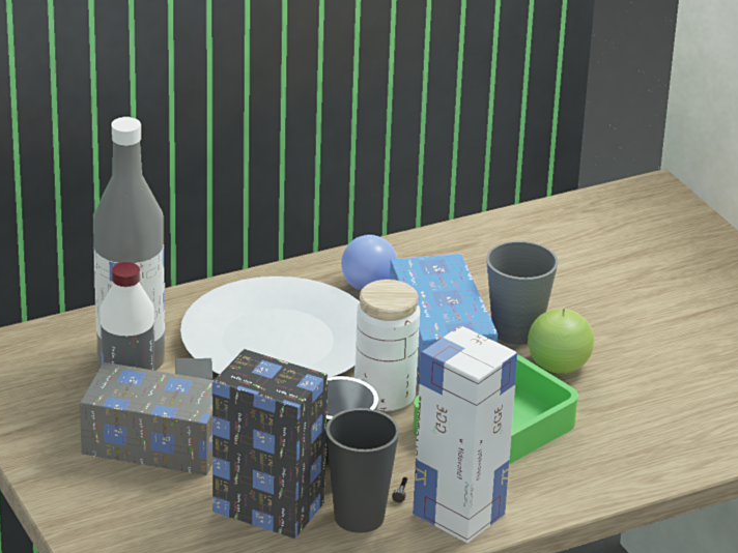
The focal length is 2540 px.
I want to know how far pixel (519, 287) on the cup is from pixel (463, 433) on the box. Around 0.36 metres.
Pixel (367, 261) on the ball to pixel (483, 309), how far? Around 0.17 metres.
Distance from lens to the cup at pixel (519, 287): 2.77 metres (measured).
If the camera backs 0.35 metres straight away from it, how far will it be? 3.12 metres.
